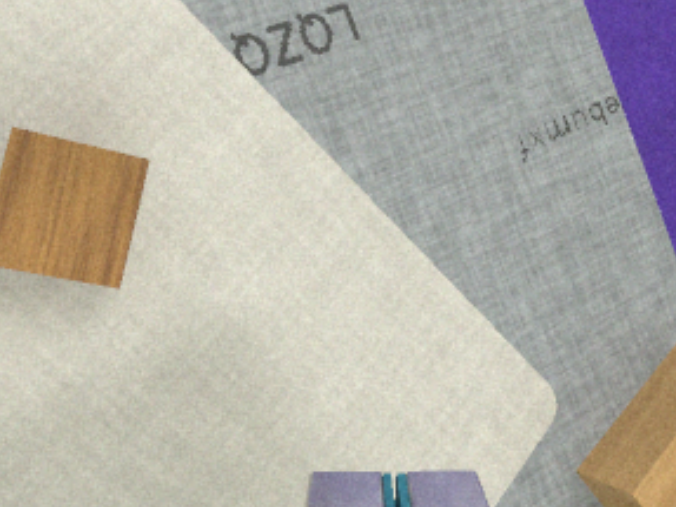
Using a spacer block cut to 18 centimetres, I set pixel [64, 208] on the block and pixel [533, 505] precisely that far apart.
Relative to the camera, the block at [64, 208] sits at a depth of 18.1 centimetres.
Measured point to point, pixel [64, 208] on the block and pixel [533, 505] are 18 centimetres apart.
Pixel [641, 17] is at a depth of 112 centimetres.
